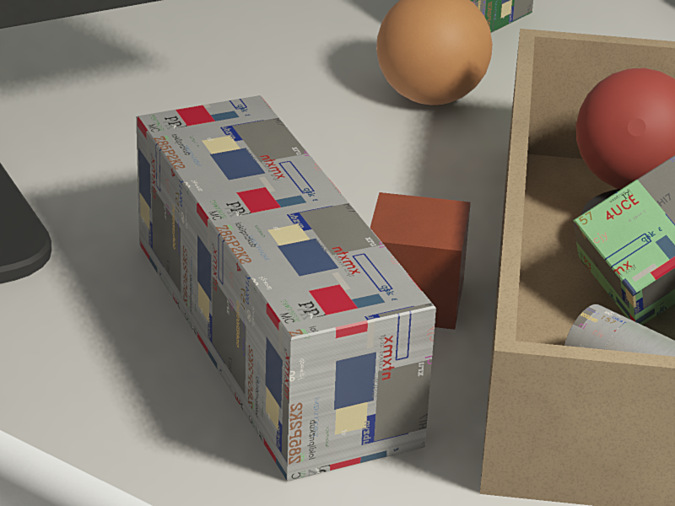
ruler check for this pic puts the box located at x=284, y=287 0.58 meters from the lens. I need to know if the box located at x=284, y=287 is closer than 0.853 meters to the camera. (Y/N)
Y
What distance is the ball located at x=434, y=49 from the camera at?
0.771 meters
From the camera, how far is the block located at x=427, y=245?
0.646 meters
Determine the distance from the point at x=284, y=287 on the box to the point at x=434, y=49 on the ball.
0.221 meters
